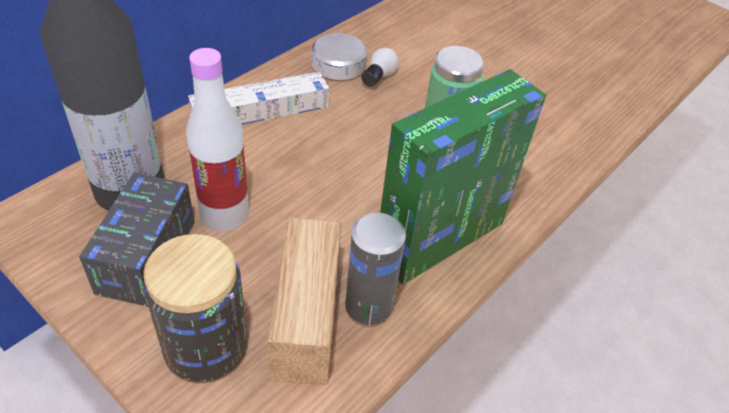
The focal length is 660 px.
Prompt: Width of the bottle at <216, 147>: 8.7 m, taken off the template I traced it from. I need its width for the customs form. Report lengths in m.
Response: I think there's been a mix-up: it looks like 0.058 m, not 8.7 m.

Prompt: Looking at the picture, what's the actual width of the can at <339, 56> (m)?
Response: 0.081 m

